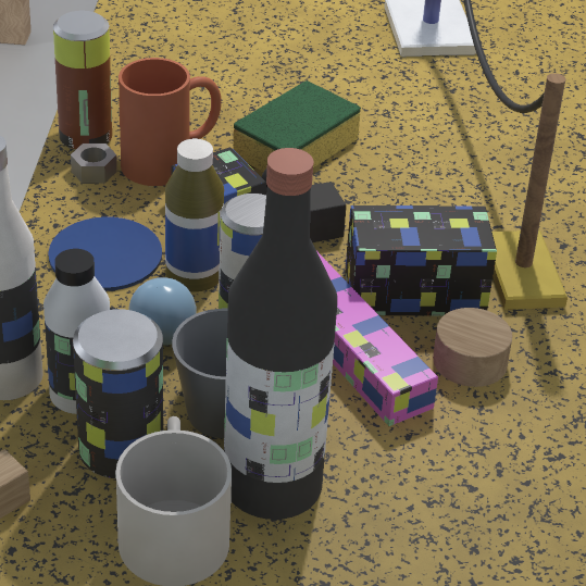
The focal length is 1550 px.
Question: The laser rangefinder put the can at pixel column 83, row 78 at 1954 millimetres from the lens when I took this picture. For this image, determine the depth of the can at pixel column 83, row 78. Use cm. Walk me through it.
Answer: Depth = 195.4 cm (given)
Answer: 195.4 cm
